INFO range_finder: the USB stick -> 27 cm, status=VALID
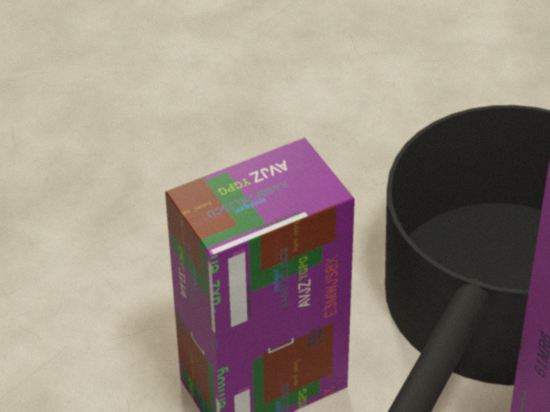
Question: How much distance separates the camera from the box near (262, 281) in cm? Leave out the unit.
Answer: 94.6

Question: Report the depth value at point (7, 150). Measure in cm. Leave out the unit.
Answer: 122.3

